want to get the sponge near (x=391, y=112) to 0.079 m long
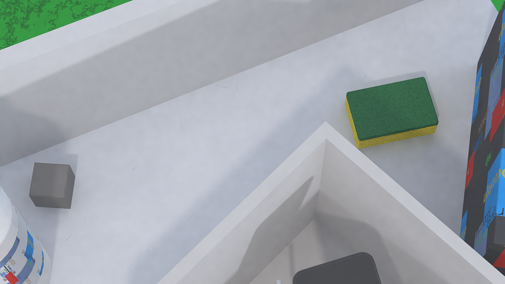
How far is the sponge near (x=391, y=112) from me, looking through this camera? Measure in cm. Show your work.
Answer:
Physical size ≈ 9.2 cm
Endpoints: (349, 121), (432, 103)
Size in the image = √((432 - 349)² + (121 - 103)²) = 85 px
Focal length ≈ 1010 px
Depth = focal length · physical size / size in the image = 1010 · 9.2 / 85 = 109.3 cm
